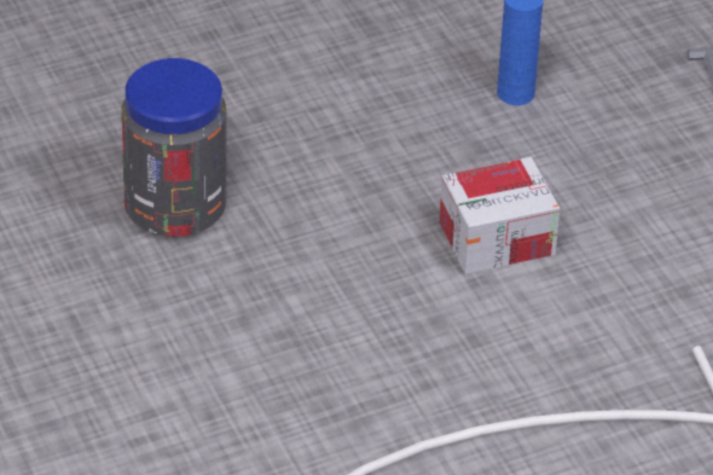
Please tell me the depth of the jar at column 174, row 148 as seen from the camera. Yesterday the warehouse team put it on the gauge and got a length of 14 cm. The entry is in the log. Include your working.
Real size = 14.0 cm (given)
Endpoints: (173, 58), (173, 236)
Apparent size = 236 - 58 = 178 px
Focal length ~ 2960 px
Depth = focal length * real size / apparent size = 2960 * 14.0 / 178 = 232.8 cm
